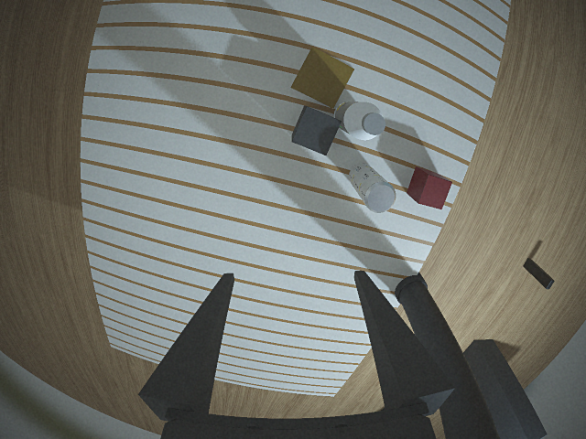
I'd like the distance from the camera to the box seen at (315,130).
0.41 metres
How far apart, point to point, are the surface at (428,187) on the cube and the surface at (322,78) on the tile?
0.288 metres
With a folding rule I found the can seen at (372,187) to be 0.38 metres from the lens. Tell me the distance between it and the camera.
0.38 metres
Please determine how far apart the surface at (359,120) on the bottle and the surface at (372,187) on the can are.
0.102 metres
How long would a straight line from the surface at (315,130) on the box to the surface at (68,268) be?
1.92 metres
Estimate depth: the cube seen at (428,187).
0.449 metres
